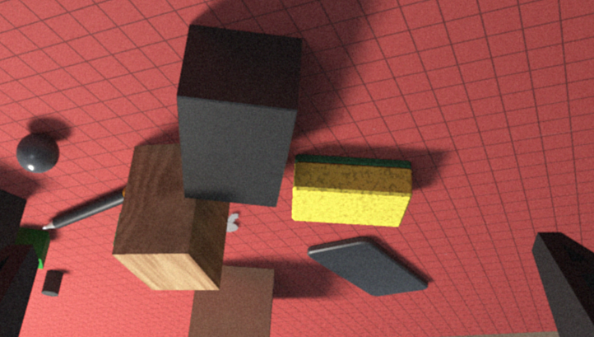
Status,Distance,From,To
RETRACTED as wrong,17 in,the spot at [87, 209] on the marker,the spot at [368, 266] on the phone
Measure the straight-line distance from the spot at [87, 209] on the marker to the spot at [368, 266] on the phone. 11 in
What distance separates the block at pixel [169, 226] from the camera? 17 in
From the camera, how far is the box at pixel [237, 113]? 13 in
